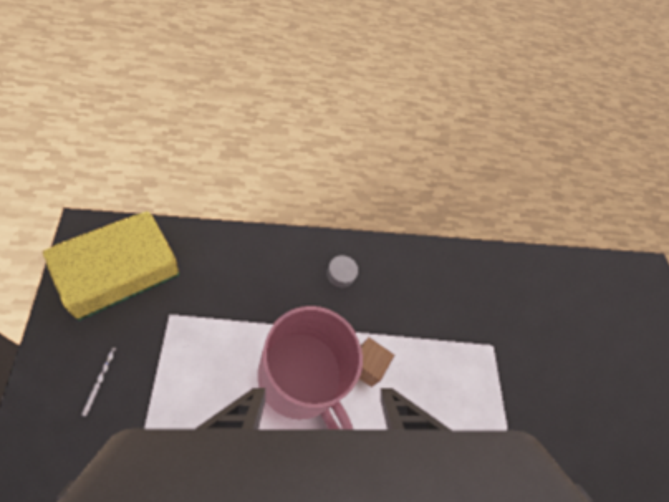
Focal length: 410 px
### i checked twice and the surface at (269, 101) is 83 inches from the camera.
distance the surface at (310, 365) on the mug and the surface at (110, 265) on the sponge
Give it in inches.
11.3 inches.

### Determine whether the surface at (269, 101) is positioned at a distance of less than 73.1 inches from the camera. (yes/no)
No.

